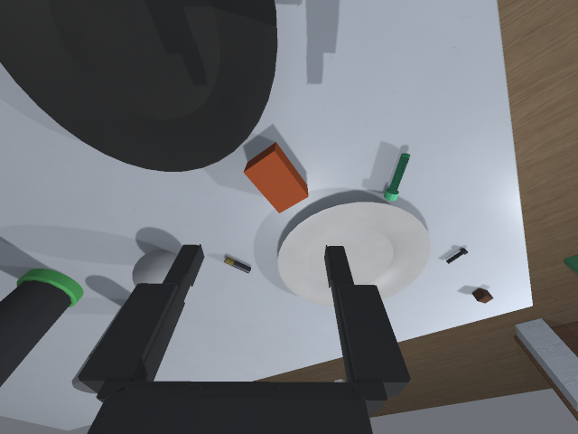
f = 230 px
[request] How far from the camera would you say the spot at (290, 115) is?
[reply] 24.1 cm
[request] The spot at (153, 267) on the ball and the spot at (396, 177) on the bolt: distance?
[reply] 33.4 cm
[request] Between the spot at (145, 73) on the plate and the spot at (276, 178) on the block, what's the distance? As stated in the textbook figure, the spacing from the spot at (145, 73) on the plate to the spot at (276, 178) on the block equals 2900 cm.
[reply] About 15.8 cm, going by the photo. Is 2900 cm a typo?
